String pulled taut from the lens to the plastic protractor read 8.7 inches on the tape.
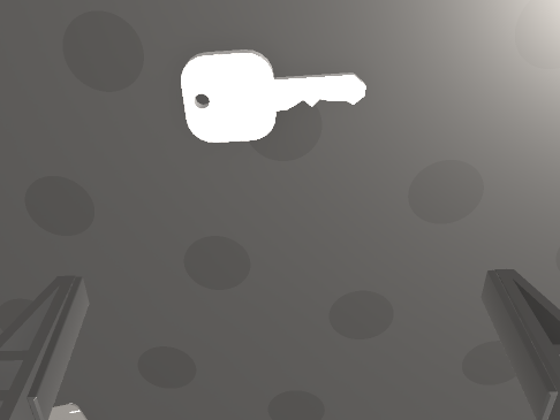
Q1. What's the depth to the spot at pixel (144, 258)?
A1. Seen from the camera, the spot at pixel (144, 258) lies at a depth of 7.3 inches.

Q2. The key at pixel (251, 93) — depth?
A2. Measured from the camera, the key at pixel (251, 93) is 6.1 inches away.

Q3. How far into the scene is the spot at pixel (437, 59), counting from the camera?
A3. The scene depth at the spot at pixel (437, 59) is 6 inches.

